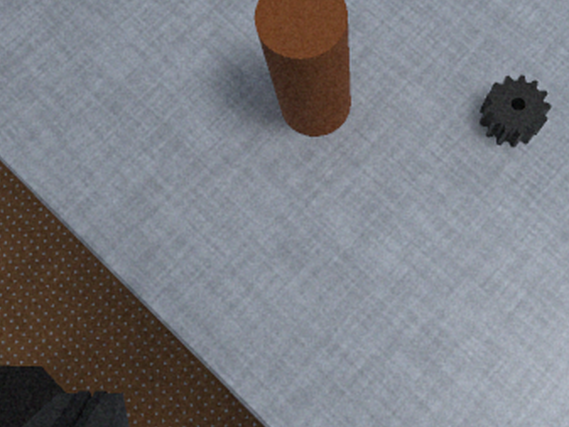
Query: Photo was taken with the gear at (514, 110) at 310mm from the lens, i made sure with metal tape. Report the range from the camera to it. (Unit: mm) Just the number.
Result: 310
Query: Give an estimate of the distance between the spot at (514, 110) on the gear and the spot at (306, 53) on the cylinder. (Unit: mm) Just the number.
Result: 119
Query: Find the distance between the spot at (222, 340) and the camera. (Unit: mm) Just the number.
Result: 320
